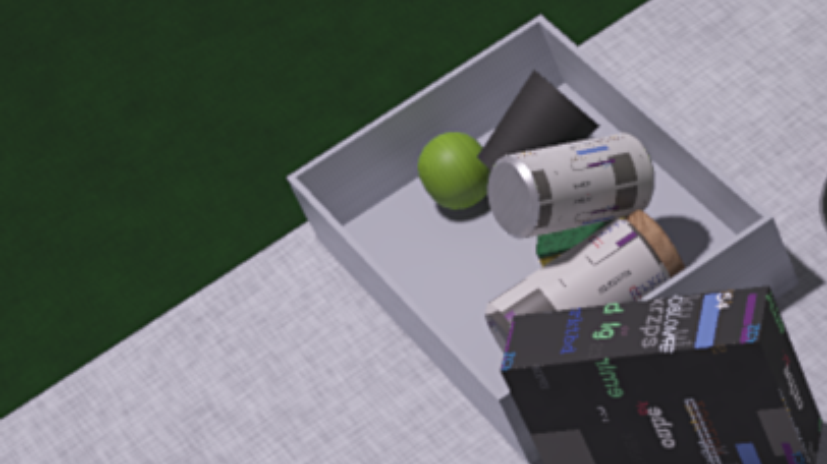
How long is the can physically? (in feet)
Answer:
0.4 ft
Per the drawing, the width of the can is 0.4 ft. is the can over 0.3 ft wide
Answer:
yes
